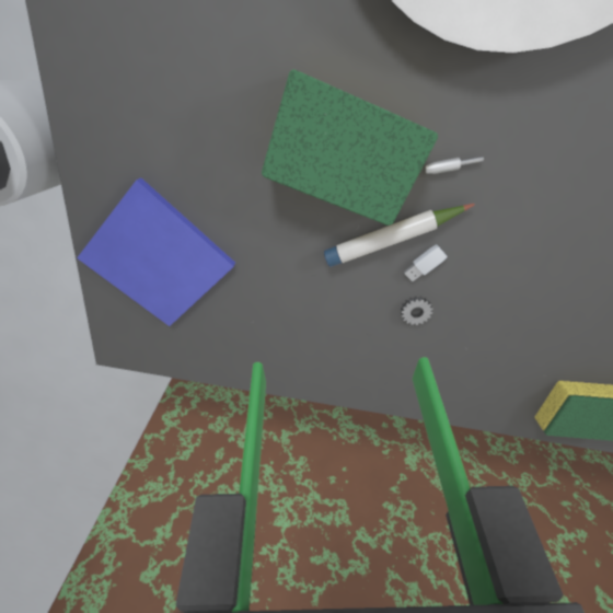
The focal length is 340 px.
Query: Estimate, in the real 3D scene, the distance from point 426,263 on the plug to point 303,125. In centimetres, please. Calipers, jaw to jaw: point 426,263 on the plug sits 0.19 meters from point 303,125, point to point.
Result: 19 centimetres
